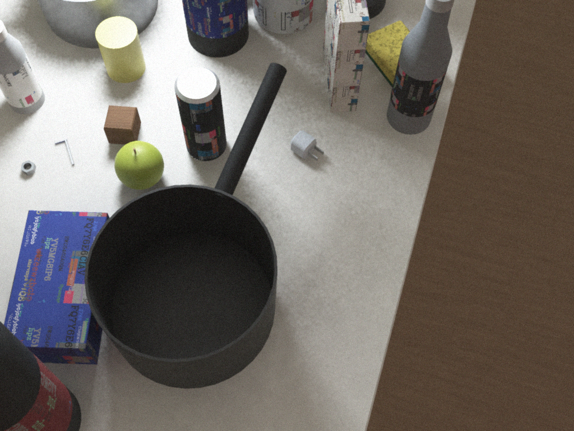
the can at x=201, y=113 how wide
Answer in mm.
51 millimeters

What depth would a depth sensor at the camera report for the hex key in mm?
963 millimeters

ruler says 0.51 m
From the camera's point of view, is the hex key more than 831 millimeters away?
no

